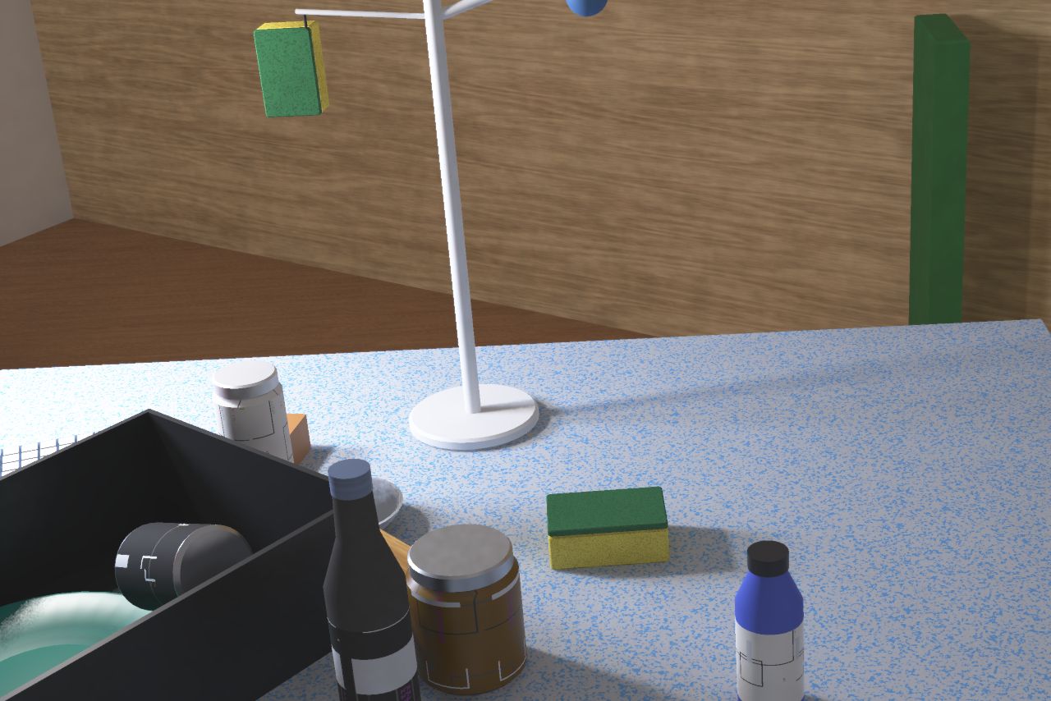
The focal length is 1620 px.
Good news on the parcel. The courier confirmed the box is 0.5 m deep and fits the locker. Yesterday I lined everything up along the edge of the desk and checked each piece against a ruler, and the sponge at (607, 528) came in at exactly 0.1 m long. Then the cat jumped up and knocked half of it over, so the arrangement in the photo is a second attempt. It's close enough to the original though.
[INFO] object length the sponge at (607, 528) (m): 0.1
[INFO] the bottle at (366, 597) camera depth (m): 1.1
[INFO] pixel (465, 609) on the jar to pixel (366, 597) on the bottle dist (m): 0.11
